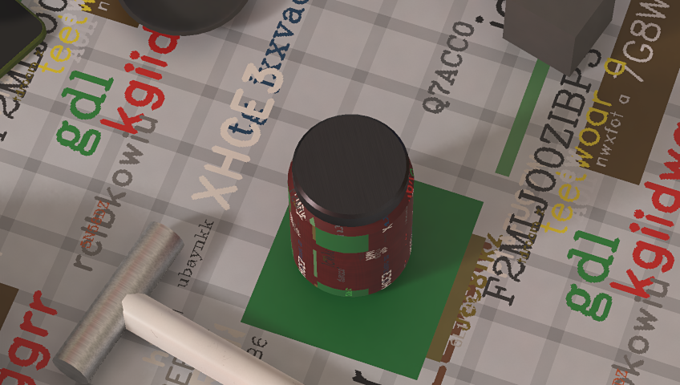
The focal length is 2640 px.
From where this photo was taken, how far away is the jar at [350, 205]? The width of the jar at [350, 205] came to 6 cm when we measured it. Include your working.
Physical size: about 6.0 cm (from the question)
Opposite edges: (289, 205), (412, 205)
Apparent size = 412 - 289 = 123 px
Depth = focal length * physical size / apparent size = 2640 * 6.0 / 123 = 128.8 cm
